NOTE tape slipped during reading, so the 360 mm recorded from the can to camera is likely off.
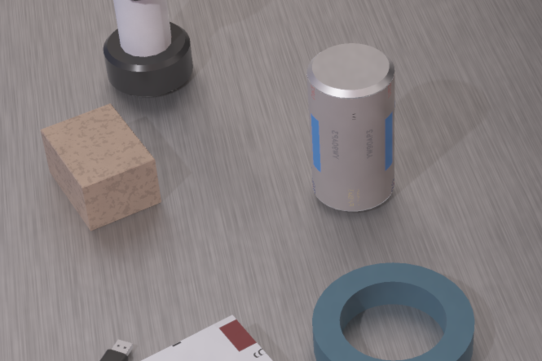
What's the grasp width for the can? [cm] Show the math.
Distance from the camera: about 107.2 cm
Opposite edges: (310, 127), (394, 127)
Apparent size = 394 - 310 = 84 px
Focal length: about 1410 px
Physical size = distance from the camera * apparent size / focal length = 107.2 * 84 / 1410 = 6.4 cm
